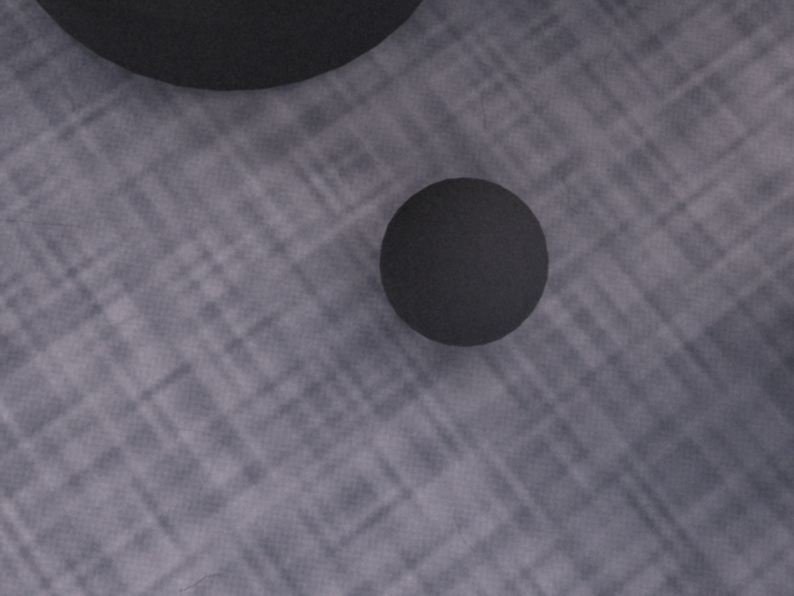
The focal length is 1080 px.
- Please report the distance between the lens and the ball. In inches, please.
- Roughly 9.9 in.
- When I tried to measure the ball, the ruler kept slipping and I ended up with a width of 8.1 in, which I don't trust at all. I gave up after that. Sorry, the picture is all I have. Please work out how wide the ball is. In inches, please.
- Roughly 1.6 in.
